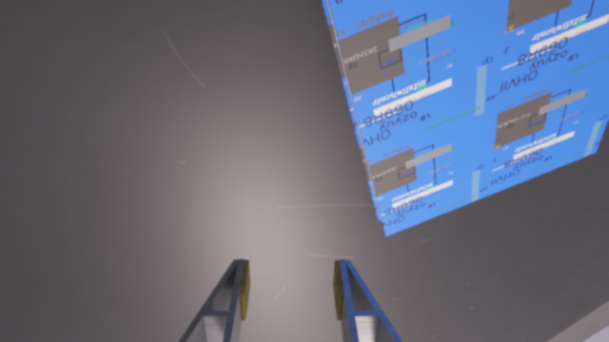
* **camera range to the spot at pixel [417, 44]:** 15 cm
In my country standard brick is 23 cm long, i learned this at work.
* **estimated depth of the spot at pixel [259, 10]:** 14 cm
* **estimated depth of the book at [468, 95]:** 18 cm
